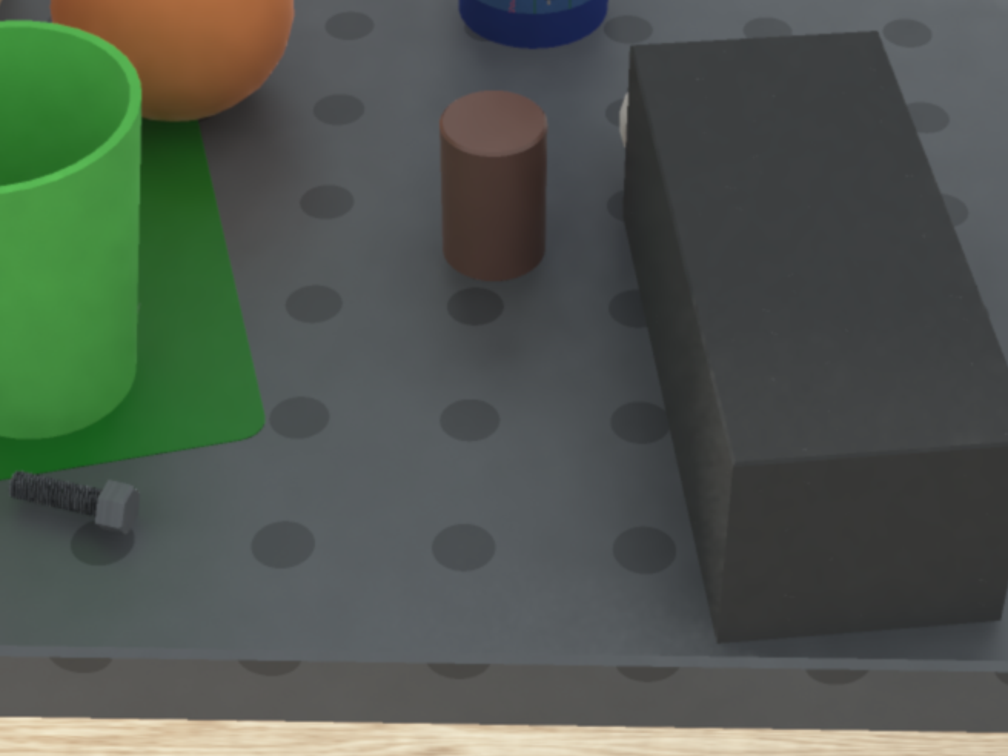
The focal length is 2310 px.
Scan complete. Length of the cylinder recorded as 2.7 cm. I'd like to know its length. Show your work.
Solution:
Actual span ≈ 2.7 cm (your figure)
Answer: 2.7 cm
